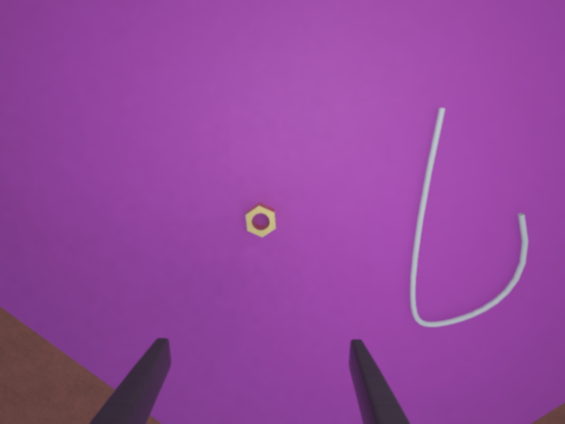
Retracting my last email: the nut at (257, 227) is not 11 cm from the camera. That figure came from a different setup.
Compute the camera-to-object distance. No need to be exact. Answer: Approximately 39 cm.
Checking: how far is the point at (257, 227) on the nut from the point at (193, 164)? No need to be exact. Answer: Approximately 10 cm.
